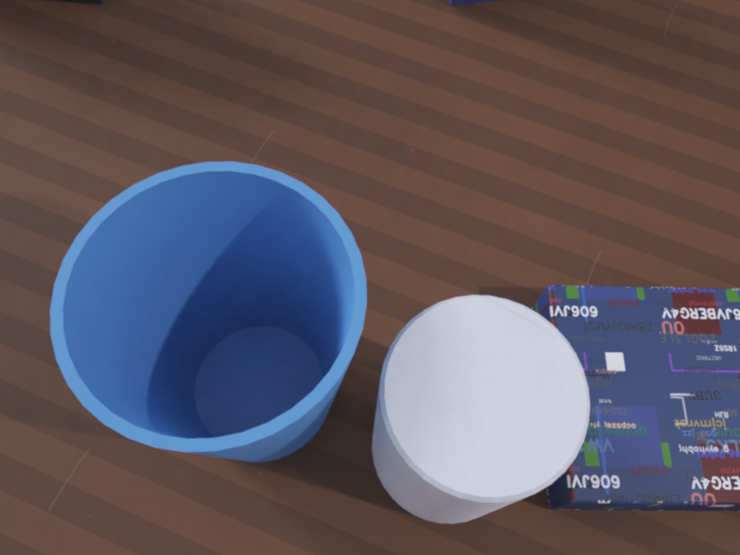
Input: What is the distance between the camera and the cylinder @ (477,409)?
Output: 17 cm
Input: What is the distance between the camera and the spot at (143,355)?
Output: 21 cm
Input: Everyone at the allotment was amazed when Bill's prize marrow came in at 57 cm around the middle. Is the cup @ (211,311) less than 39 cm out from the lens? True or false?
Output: True
